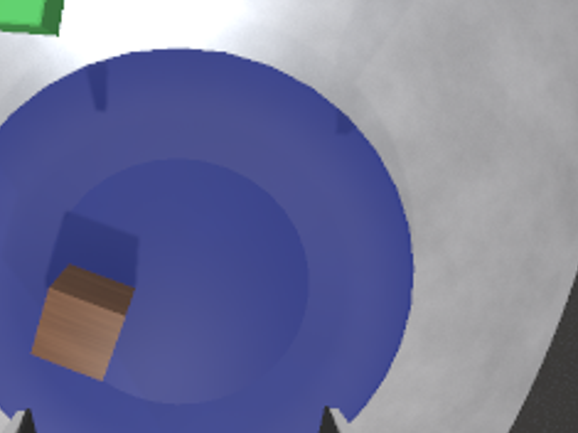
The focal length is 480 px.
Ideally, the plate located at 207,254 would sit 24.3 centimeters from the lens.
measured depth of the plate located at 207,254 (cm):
23.9
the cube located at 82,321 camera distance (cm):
19.5
